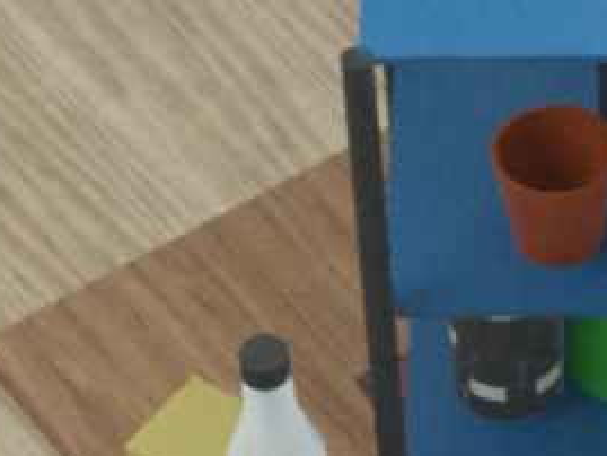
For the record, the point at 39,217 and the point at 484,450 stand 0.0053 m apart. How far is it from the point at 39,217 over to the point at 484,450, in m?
0.0053 m can't be right. It looks like about 1.57 m.
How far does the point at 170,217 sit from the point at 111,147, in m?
I get 0.13 m.
